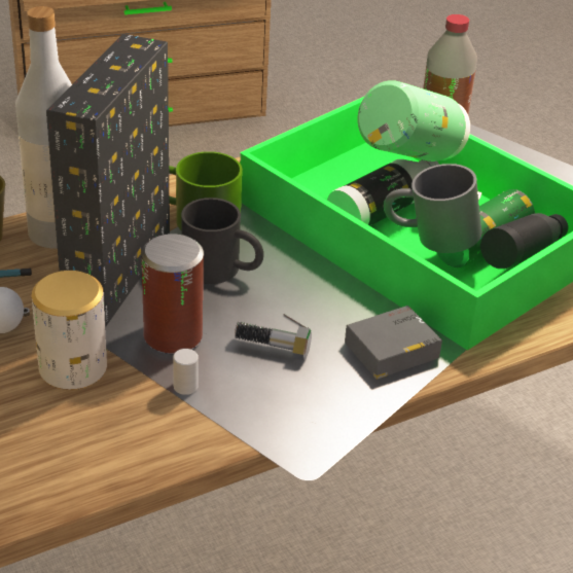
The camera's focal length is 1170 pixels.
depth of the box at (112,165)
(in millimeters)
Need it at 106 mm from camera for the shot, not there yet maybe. about 1236 mm
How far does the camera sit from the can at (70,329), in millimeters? about 1189 mm
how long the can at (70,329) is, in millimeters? about 126 mm
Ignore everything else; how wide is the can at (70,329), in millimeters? about 71 mm
